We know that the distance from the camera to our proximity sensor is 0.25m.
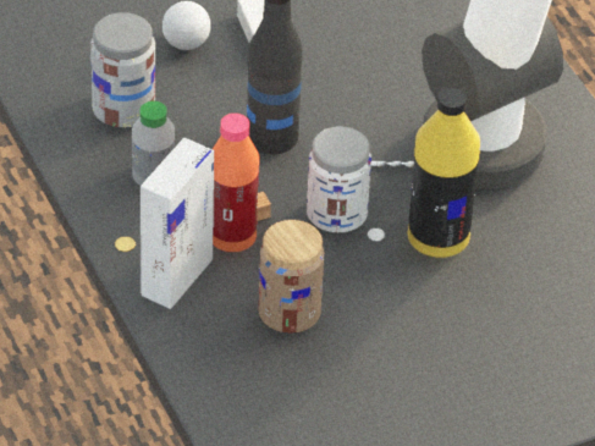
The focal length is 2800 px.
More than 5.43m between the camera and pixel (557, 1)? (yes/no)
no

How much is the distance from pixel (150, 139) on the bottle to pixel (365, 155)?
roughly 0.24m

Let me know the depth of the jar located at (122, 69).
roughly 3.14m

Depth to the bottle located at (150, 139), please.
roughly 3.1m

